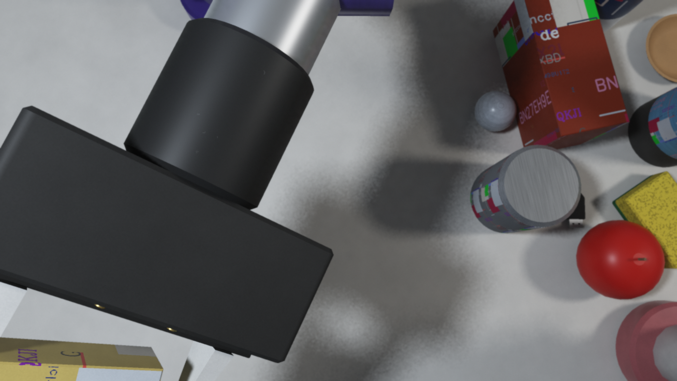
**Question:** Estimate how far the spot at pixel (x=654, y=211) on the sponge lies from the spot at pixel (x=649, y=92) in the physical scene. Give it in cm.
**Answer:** Approximately 14 cm.

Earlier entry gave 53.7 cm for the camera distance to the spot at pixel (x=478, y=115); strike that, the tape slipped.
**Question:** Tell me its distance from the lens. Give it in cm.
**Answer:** Approximately 58 cm.

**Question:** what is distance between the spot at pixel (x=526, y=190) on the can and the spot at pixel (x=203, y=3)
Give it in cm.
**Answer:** Approximately 38 cm.

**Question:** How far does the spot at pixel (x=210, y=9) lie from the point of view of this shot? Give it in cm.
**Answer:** Approximately 26.6 cm.

